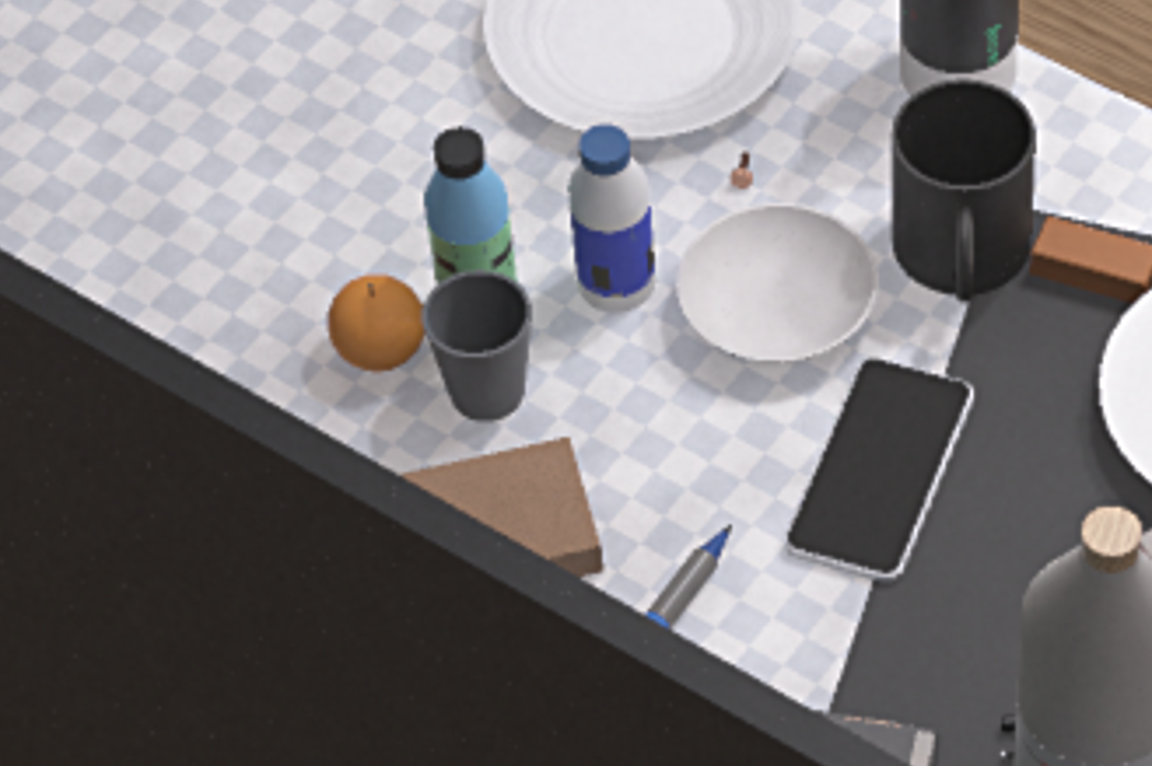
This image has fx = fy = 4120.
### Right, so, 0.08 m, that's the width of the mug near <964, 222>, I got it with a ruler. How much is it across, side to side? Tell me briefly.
For the mug near <964, 222>, the width is 0.08 m.

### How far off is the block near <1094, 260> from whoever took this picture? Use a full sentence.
Measured from the camera, the block near <1094, 260> is 2.46 m away.

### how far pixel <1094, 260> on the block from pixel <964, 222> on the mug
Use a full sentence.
Measured point to point, pixel <1094, 260> on the block and pixel <964, 222> on the mug are 0.1 m apart.

